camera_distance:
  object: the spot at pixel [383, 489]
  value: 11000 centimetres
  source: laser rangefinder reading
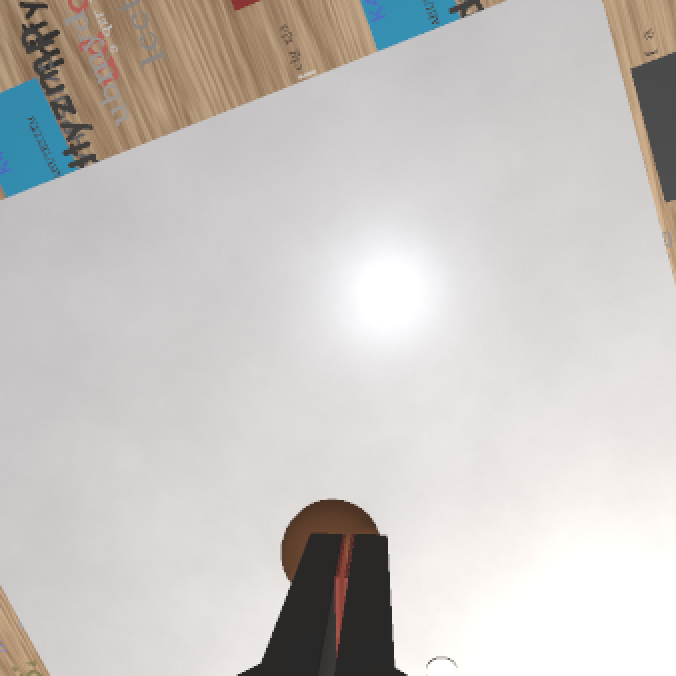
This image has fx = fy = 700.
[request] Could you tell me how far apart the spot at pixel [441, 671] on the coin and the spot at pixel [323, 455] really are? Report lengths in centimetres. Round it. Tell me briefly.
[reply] approx 16 centimetres
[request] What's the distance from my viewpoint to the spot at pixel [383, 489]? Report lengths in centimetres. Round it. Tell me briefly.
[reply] About 41 centimetres, going by the photo. Is 11000 centimetres a typo?
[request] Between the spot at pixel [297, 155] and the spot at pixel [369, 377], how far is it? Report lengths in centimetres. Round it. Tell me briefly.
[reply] Approximately 13 centimetres.
